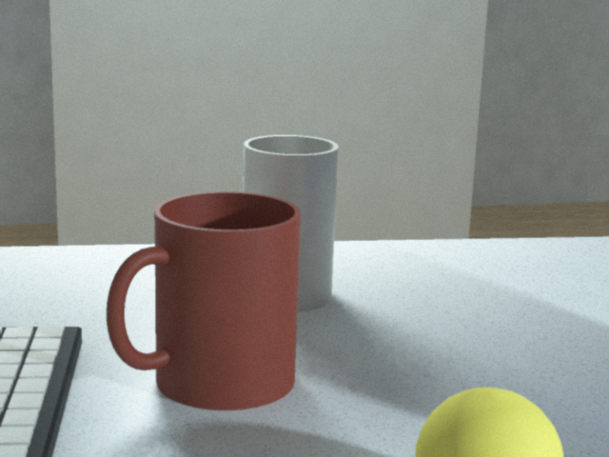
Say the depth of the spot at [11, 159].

roughly 3.072m

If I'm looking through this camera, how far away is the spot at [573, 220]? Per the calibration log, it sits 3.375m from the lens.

3.375m

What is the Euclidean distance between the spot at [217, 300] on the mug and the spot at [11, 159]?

roughly 2.637m

